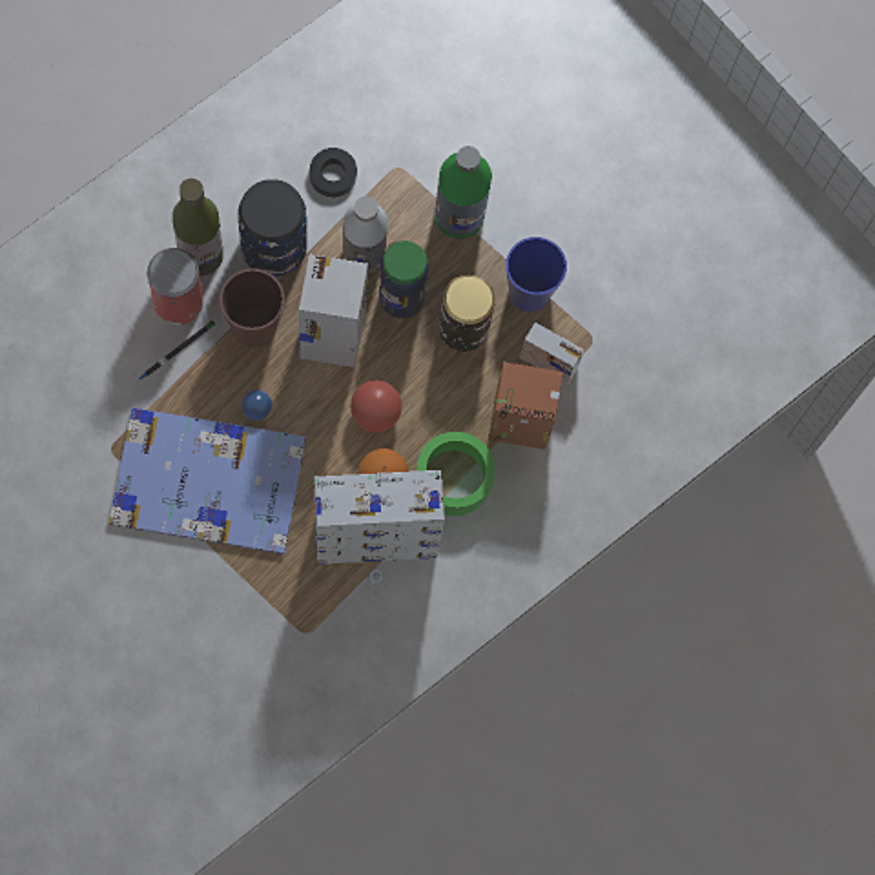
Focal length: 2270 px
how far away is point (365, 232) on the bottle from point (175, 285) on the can around 0.25 m
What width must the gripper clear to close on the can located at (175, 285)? around 0.06 m
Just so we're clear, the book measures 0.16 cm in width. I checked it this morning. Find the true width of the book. I think there's been a mix-up: it looks like 0.16 m, not 0.16 cm.
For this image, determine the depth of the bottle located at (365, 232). around 2.89 m
